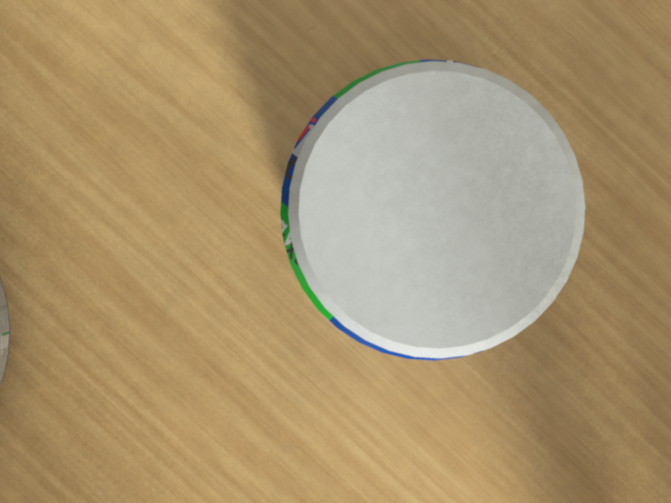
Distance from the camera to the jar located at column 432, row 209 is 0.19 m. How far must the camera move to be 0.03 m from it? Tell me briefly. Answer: Going by the figure you gave, it's 0.16 m.
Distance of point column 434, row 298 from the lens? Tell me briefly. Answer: The z-distance from the camera to point column 434, row 298 is 0.19 m.
